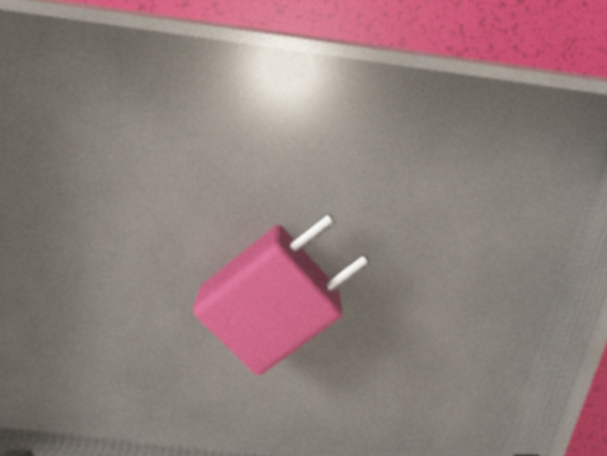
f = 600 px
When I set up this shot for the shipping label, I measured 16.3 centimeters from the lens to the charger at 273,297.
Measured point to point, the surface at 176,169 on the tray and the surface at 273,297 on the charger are 4.5 centimeters apart.
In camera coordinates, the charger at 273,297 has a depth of 16.3 centimeters.
